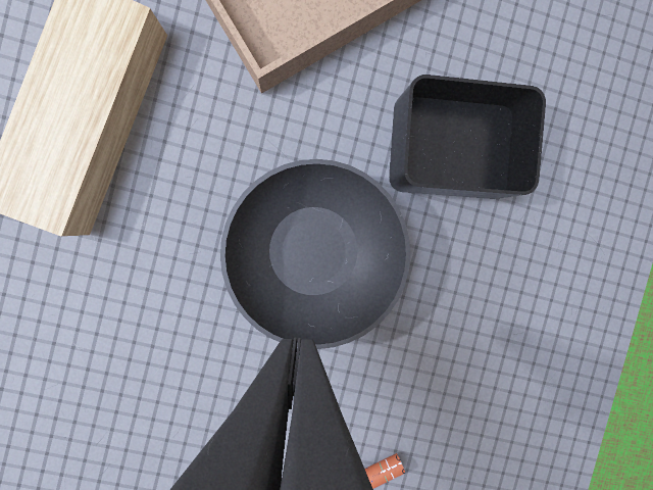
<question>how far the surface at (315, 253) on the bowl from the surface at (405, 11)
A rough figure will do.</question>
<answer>19 cm</answer>
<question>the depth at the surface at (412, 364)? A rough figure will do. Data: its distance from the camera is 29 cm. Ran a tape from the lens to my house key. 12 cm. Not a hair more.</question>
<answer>29 cm</answer>
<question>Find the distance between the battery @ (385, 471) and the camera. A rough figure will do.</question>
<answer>28 cm</answer>
